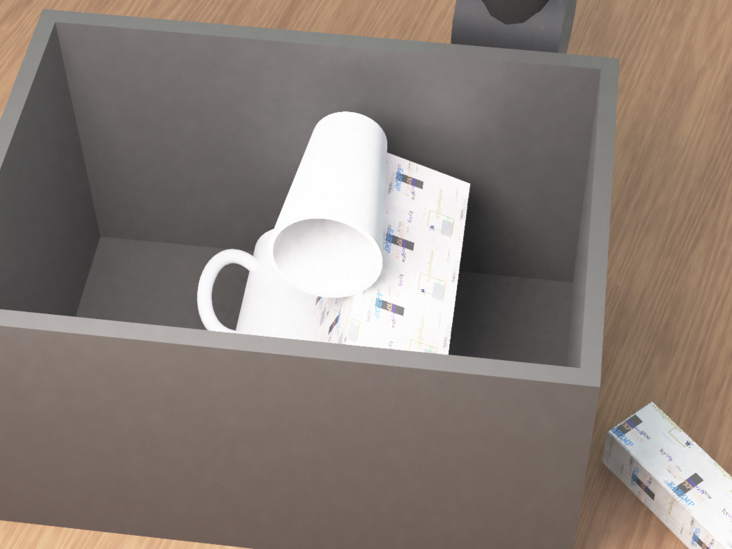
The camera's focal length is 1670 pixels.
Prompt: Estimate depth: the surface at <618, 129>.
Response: 133.5 cm

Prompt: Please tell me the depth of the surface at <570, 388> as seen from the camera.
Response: 91.3 cm

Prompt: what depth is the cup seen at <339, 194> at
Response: 101.8 cm

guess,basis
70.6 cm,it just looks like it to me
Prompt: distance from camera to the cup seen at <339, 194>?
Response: 101.8 cm

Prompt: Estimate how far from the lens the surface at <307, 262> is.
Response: 106 cm

